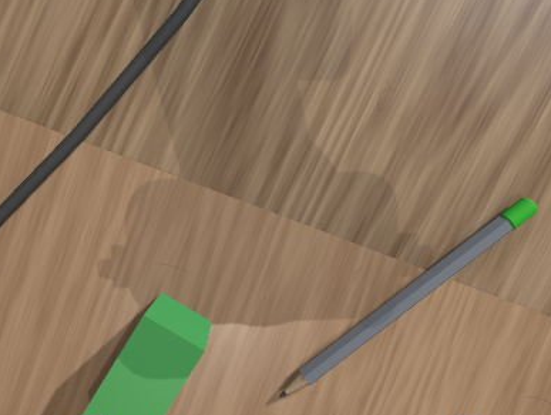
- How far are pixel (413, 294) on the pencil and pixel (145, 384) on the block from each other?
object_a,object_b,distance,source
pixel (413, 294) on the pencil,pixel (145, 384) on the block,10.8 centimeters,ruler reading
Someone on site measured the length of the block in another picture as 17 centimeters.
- 10.8 centimeters
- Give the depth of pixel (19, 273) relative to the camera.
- approx. 17 centimeters
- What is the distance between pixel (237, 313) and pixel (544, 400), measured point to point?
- approx. 14 centimeters
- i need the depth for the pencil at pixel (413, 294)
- approx. 17.4 centimeters
